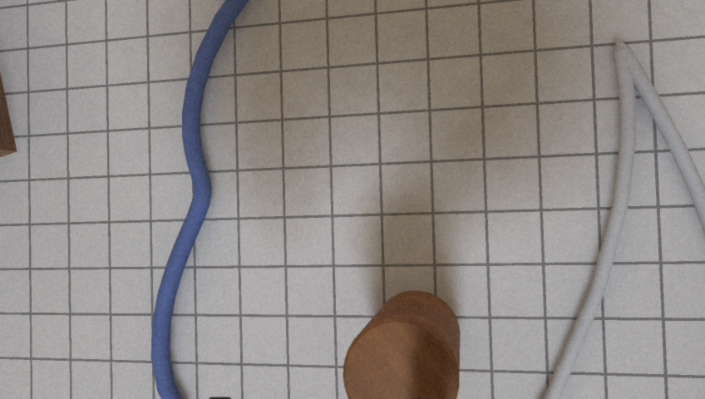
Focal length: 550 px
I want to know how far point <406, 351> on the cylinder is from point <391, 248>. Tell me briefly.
Taking depth into account, point <406, 351> on the cylinder and point <391, 248> are 59 mm apart.
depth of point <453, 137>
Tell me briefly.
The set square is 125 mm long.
Point <453, 137> sits 193 mm from the camera.
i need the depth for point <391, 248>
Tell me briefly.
Seen from the camera, point <391, 248> lies at a depth of 196 mm.
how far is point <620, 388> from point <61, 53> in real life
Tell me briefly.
In the real scene, point <61, 53> and point <620, 388> are separated by 244 mm, point to point.
